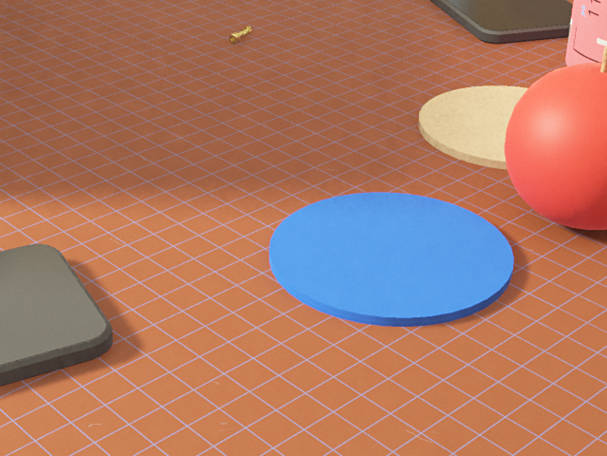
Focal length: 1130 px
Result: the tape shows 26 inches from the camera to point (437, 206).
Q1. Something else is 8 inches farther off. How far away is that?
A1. Going by the figure you gave, it's 34 inches.

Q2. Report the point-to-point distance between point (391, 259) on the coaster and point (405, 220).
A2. Straight line: 1.8 inches.

